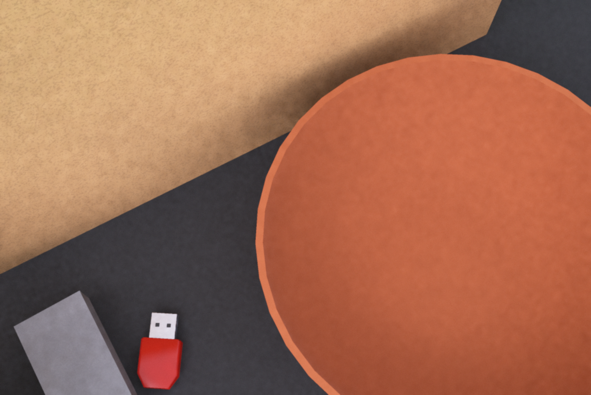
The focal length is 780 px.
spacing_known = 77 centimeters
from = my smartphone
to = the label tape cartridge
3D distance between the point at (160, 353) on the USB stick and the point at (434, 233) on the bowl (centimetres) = 14.1
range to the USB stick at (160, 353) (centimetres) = 35.7
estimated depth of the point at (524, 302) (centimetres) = 36.7
